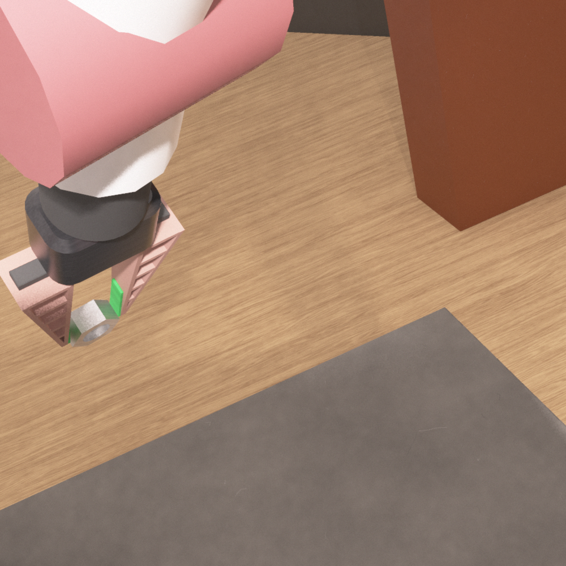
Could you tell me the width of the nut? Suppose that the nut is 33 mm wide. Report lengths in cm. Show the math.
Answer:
Physical span: about 3.3 cm (from the question)
There's nothing to calculate: the width is 3.3 cm.
